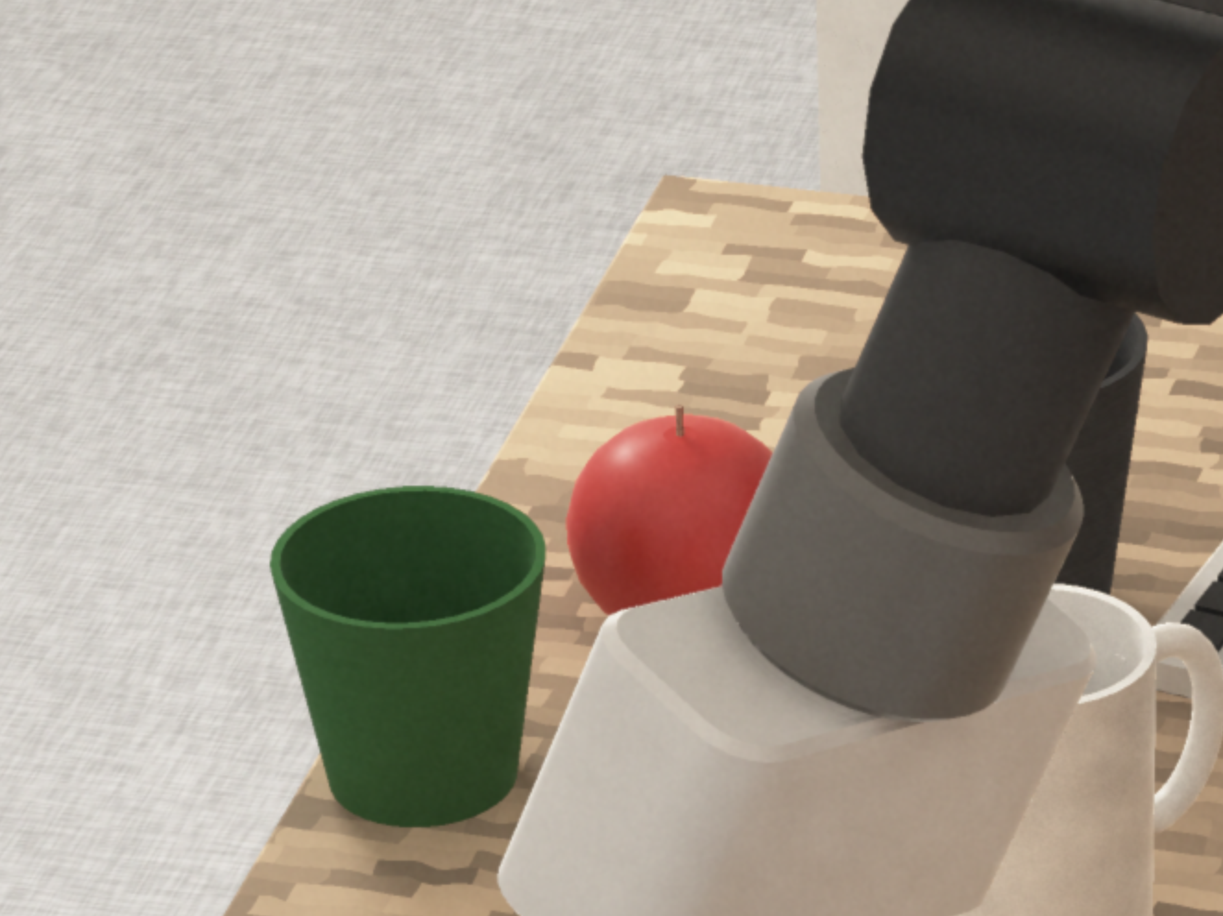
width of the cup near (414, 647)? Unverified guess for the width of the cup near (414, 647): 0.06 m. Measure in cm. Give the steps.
Distance ≈ 171.2 cm
Edges: (302, 686), (537, 622)
Span in pixels = √((537 − 302)² + (686 − 622)²) = 244 px
Focal length ≈ 5780 px
True span = distance × span in pixels ÷ focal length = 171.2 × 244 ÷ 5780 = 7.2 cm
